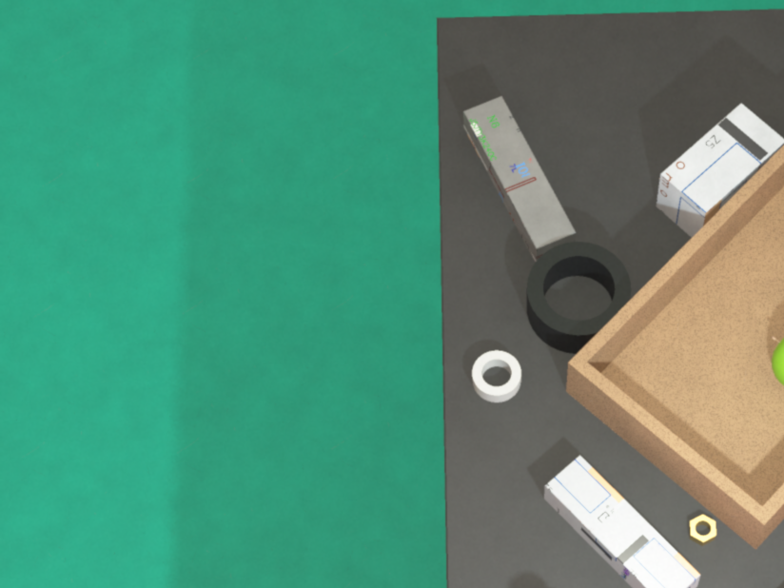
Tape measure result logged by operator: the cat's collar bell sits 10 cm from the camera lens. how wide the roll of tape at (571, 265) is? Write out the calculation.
Depth ≈ 219.2 cm
Opposite edges: (534, 329), (611, 252)
Apparent size = √((611 − 534)² + (329 − 252)²) = 109 px
Focal length ≈ 2060 px
Real size = depth × apparent size ÷ focal length = 219.2 × 109 ÷ 2060 = 11.6 cm
